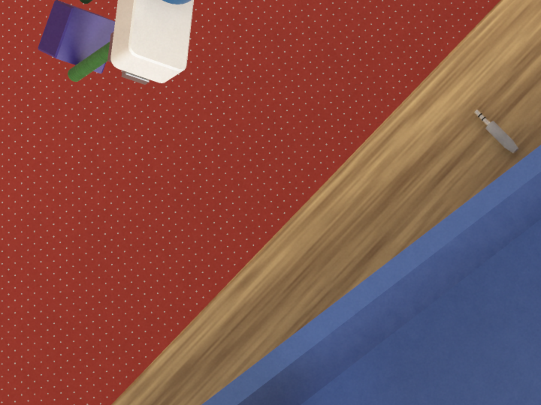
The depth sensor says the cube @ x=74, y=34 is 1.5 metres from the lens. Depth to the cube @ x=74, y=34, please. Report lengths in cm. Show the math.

Distance = 150.0 cm (as stated)
There's nothing to calculate: the depth is 150.0 cm.
